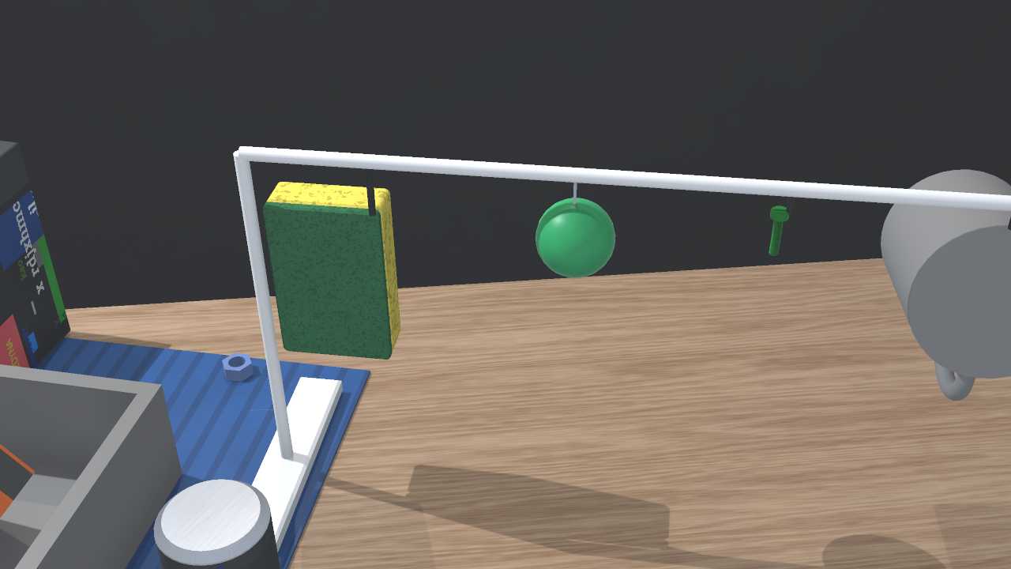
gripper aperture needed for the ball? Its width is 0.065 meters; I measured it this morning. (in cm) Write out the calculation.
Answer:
Actual size = 6.5 cm (from the question)
No estimate is needed, so the answer is 6.5 cm.
